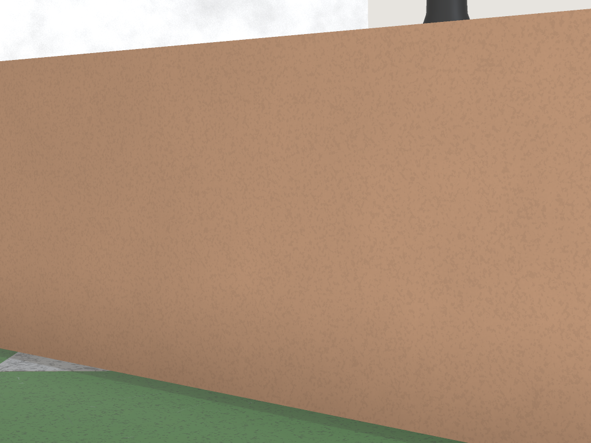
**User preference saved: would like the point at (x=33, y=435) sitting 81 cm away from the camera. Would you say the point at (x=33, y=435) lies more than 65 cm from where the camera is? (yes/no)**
No.

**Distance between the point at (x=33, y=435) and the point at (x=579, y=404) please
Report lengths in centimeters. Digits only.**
16

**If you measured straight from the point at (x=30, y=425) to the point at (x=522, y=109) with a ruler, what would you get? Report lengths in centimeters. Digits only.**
18

